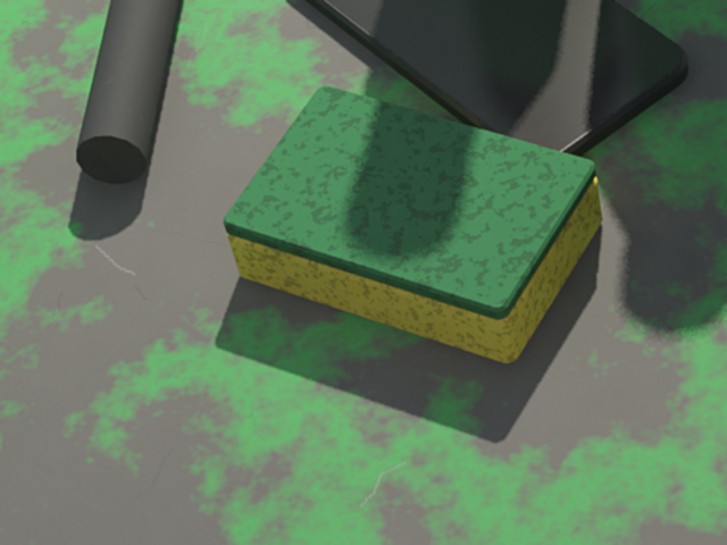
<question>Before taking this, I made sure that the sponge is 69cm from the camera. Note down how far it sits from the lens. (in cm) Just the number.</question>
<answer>69</answer>
